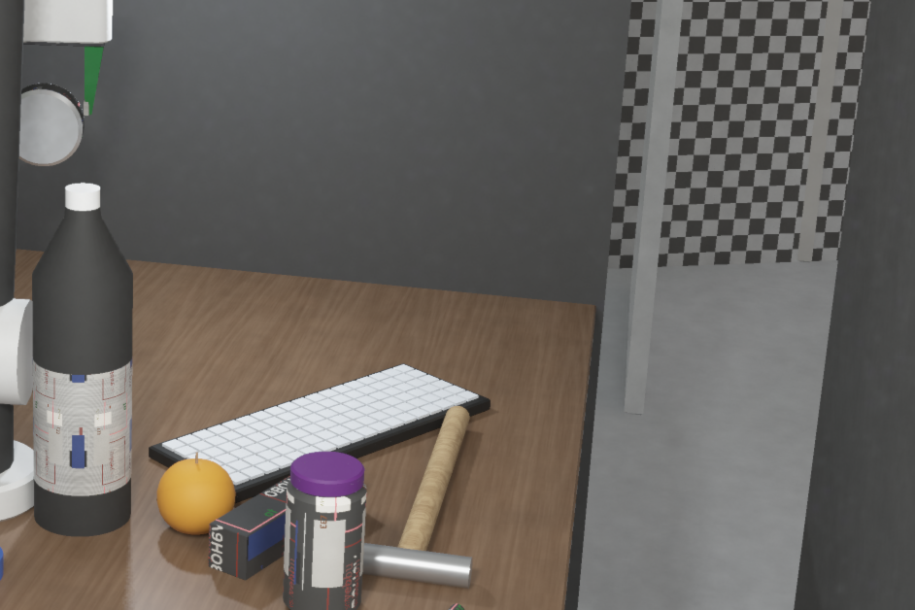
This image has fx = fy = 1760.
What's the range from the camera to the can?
1.87 m
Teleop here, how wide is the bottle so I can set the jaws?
0.09 m
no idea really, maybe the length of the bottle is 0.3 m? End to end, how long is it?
0.32 m
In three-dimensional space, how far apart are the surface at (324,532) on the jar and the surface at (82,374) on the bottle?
0.26 m
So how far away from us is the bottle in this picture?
1.53 m
